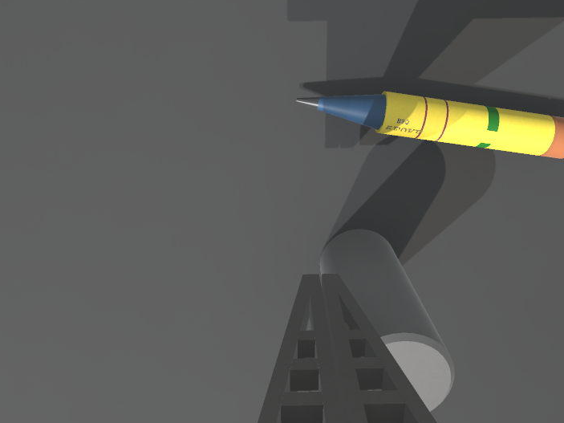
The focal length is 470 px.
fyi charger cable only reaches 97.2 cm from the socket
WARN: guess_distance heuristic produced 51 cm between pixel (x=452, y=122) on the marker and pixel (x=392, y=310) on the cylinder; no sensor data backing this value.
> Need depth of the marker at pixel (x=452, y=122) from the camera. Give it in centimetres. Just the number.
13.8
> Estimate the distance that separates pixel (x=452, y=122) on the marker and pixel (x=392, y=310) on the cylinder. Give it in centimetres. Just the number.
6
